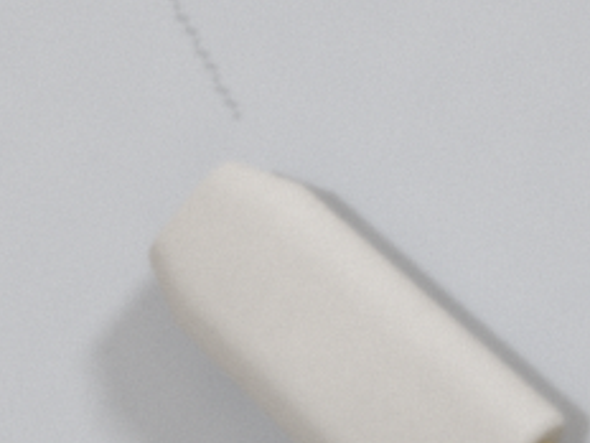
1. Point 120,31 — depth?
14 centimetres
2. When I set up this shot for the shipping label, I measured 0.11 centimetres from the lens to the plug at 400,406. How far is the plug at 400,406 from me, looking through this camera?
Roughly 11 centimetres. The 0.11 centimetres figure must have the wrong number or unit.
